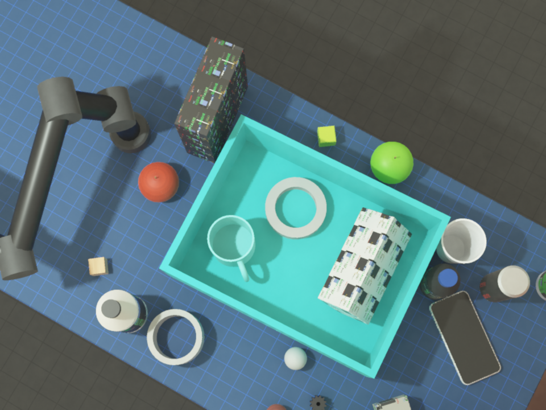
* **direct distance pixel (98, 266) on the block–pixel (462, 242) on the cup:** 0.66 metres
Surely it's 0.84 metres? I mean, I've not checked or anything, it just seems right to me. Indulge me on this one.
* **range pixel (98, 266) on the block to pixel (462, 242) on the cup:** 0.66 metres
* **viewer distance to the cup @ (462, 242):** 1.5 metres
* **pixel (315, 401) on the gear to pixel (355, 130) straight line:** 0.5 metres
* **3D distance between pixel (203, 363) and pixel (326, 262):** 0.29 metres
